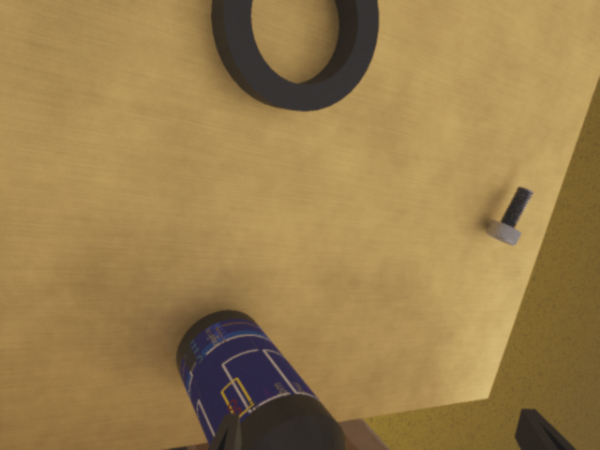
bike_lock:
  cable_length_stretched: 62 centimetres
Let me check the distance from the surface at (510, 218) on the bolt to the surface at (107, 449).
approx 40.2 centimetres
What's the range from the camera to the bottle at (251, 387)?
Roughly 25.9 centimetres from the viewpoint.
